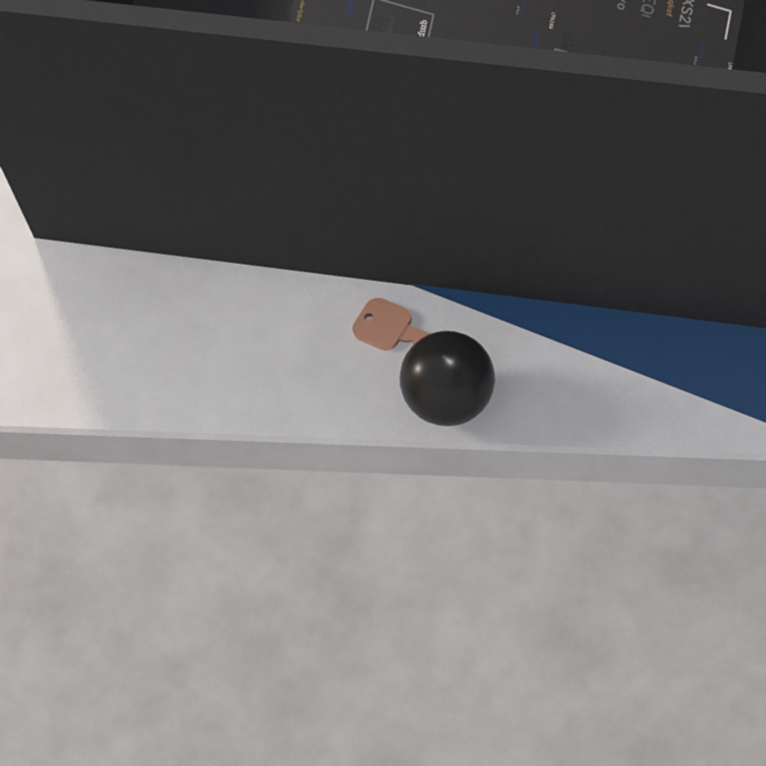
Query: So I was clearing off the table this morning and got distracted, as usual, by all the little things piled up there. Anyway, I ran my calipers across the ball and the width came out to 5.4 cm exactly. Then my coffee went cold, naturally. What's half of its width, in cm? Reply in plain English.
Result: That would be 2.7 cm.
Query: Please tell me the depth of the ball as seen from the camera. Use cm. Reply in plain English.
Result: That's 158.5 cm.
